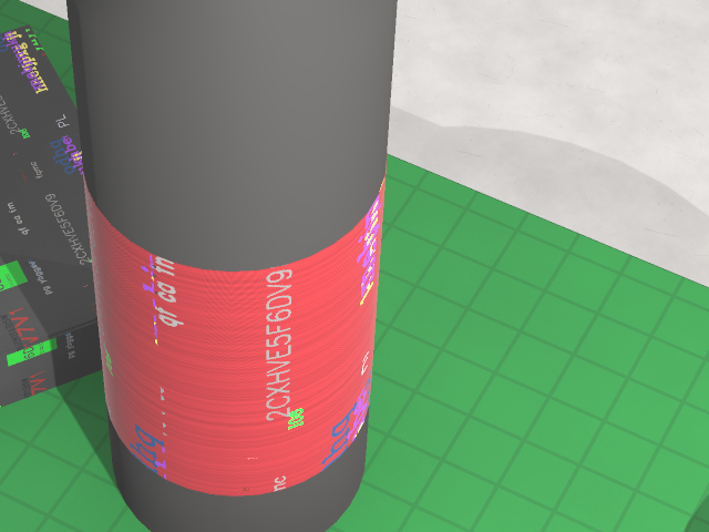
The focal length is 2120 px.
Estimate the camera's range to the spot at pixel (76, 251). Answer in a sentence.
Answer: The range from the camera to the spot at pixel (76, 251) is 75.1 cm.
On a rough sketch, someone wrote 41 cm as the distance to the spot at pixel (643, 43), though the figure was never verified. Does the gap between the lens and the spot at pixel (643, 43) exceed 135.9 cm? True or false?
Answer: True
